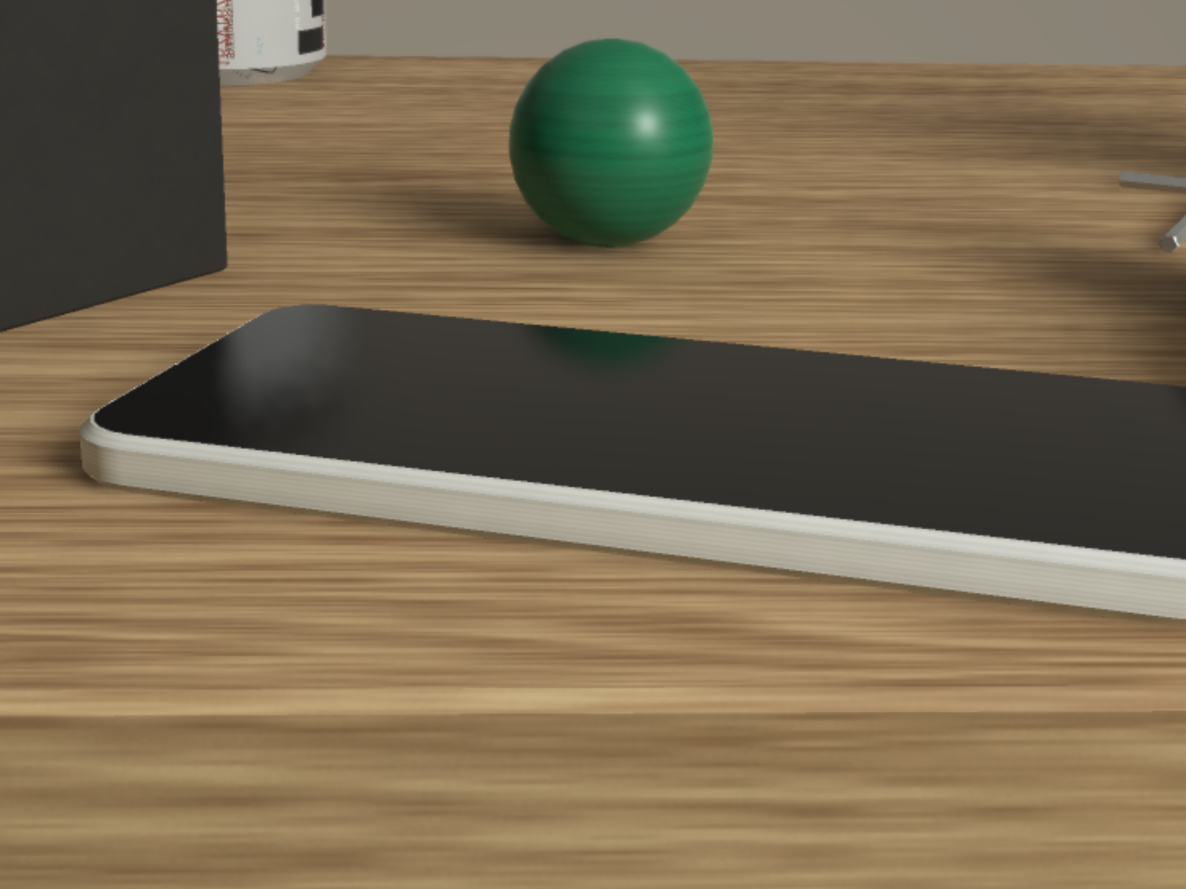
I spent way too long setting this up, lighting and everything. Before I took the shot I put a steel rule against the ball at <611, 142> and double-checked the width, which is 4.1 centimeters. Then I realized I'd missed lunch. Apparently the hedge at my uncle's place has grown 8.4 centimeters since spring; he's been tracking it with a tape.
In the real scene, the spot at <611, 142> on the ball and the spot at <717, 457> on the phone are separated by 13.9 centimeters, point to point.
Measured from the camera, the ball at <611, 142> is 36.1 centimeters away.
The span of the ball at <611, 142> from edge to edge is 4.1 centimeters.
